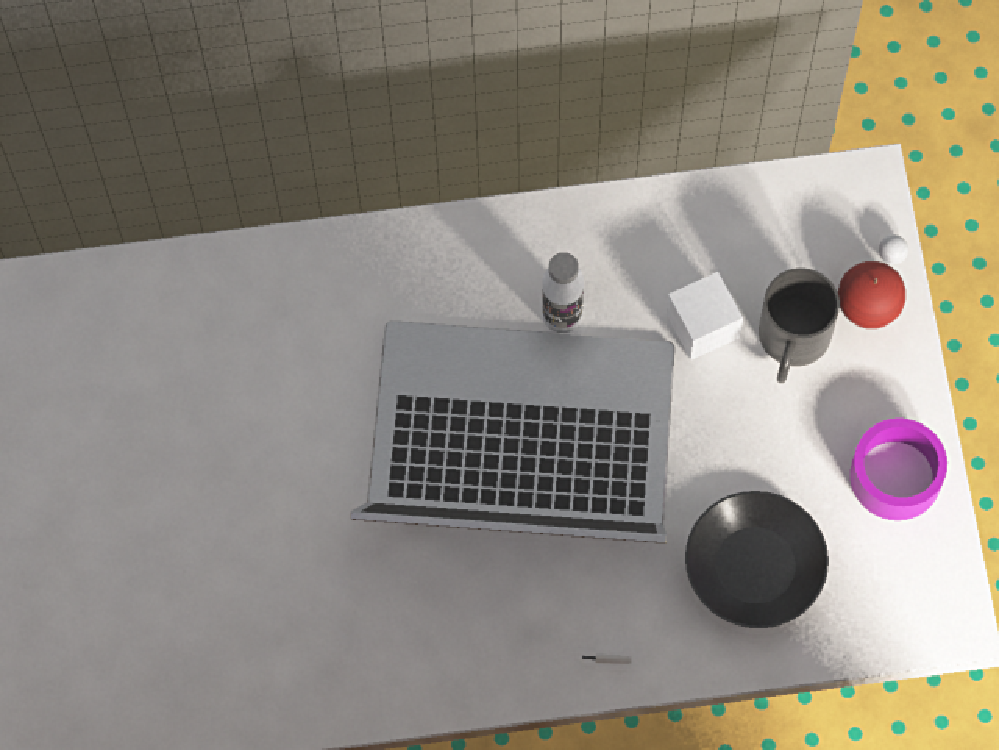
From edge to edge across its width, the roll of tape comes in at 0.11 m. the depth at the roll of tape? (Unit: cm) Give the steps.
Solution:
Physical size = 11.0 cm (as stated)
Opposite edges: (856, 452), (940, 486)
Apparent size = sqrt((940 - 856)**2 + (486 - 452)**2) = 91 px
Focal length ~ 2980 px
Depth = focal length * physical size / apparent size = 2980 * 11.0 / 91 = 360.2 cm
